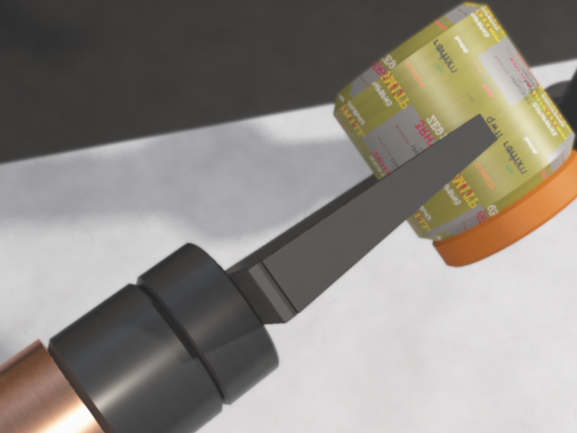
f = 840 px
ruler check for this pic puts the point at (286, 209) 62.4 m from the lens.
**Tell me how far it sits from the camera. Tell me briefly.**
62.4 m can't be right. It looks like about 62.4 cm.

